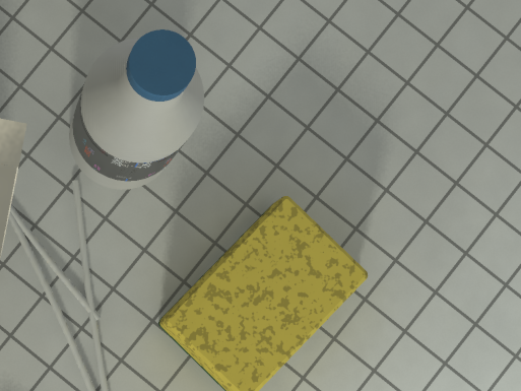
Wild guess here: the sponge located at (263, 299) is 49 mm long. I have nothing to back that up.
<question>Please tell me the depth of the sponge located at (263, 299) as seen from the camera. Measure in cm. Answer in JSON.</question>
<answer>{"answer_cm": 103.7}</answer>
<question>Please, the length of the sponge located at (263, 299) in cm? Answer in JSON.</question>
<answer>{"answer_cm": 10}</answer>
